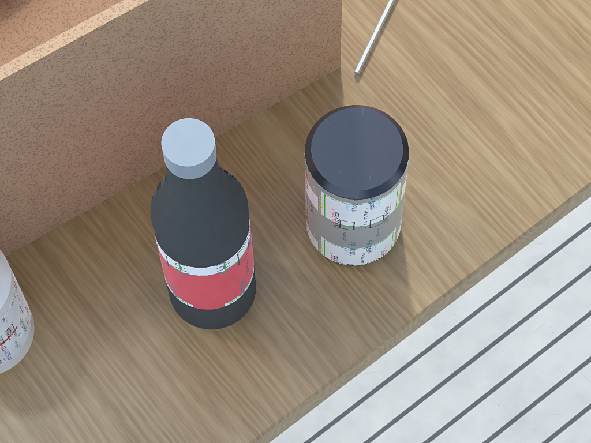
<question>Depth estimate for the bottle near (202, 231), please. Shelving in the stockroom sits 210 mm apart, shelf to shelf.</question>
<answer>992 mm</answer>
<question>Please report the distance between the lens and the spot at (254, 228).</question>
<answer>1162 mm</answer>
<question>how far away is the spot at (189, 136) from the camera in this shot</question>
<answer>934 mm</answer>
